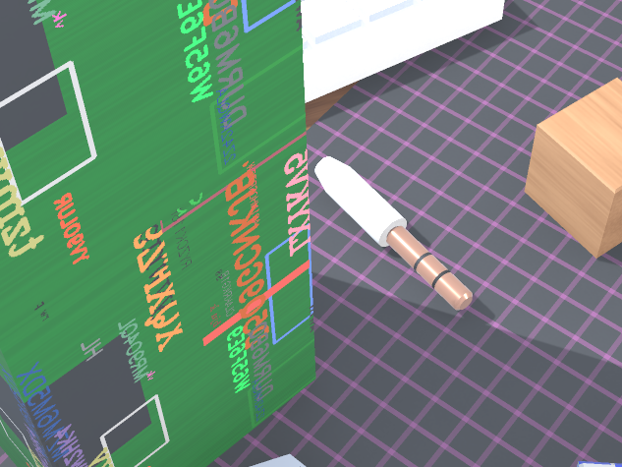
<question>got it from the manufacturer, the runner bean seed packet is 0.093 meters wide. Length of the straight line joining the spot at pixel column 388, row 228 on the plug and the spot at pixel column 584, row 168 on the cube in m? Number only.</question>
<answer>0.055</answer>
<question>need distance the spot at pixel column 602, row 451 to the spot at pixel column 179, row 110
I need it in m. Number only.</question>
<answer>0.152</answer>
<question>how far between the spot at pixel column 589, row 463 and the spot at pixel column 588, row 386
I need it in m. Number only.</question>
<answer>0.057</answer>
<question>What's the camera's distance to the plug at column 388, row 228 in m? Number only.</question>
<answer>0.326</answer>
